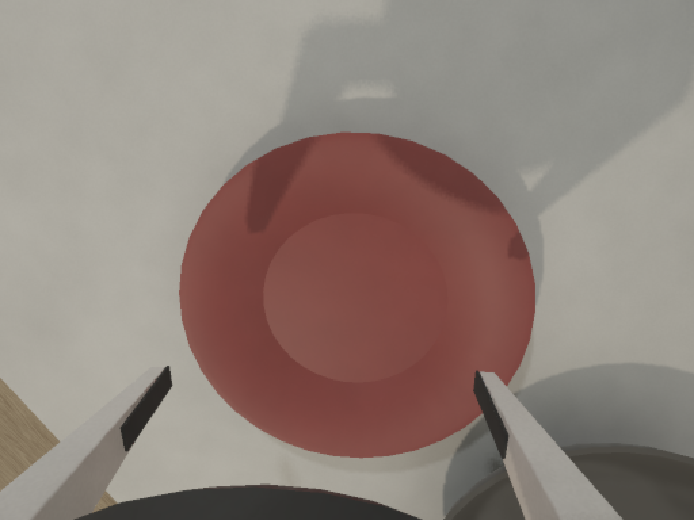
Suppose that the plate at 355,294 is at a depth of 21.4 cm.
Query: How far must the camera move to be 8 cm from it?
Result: That would be 13.4 cm.
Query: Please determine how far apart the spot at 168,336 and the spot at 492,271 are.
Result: Going straight from the spot at 168,336 to the spot at 492,271 covers 17.5 cm.
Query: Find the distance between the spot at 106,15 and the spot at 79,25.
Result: The 3D distance between the spot at 106,15 and the spot at 79,25 comes to 1.4 cm.
